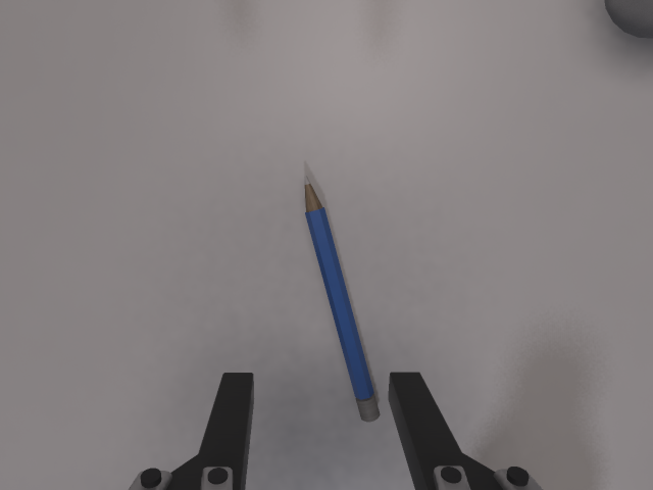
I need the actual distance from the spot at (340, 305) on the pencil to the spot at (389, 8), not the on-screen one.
136 mm
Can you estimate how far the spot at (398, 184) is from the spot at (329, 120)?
44 mm
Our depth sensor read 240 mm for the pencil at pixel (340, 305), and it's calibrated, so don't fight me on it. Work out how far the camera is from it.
240 mm
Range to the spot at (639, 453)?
257 mm
